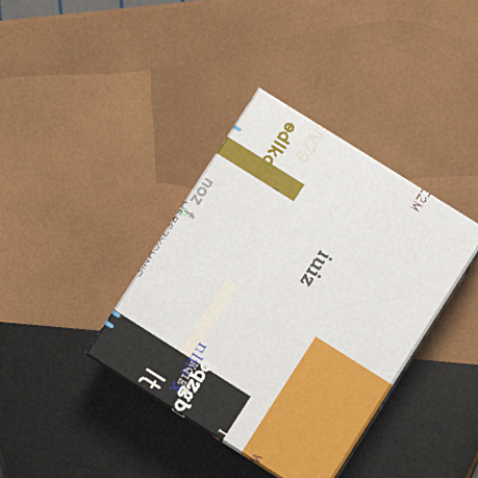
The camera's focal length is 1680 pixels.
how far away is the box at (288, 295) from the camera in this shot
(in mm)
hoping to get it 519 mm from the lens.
456
